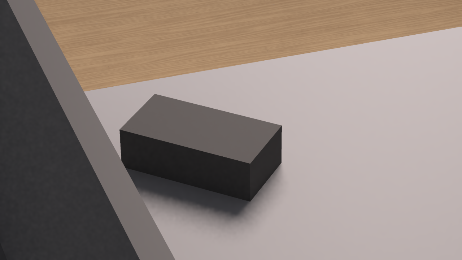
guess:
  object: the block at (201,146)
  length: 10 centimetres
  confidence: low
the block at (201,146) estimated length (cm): 8
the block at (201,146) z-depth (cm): 74.8
